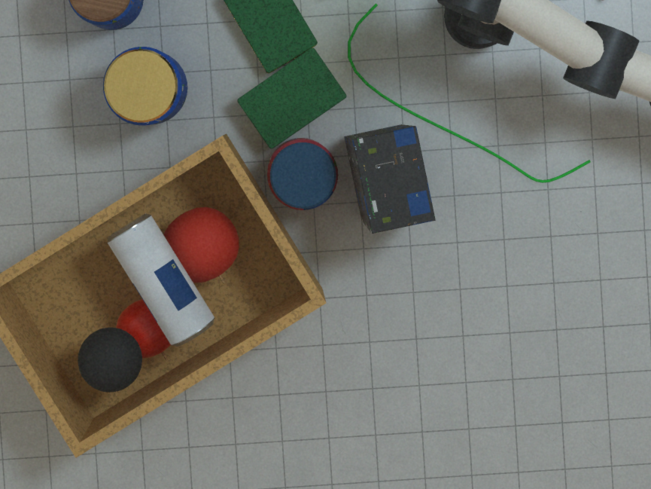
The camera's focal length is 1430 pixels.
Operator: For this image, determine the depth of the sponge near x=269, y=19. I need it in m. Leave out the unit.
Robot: 1.53
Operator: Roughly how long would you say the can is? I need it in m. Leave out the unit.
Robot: 0.13
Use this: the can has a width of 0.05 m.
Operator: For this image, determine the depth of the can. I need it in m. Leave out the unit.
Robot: 1.37
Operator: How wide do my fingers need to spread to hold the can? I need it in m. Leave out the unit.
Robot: 0.05
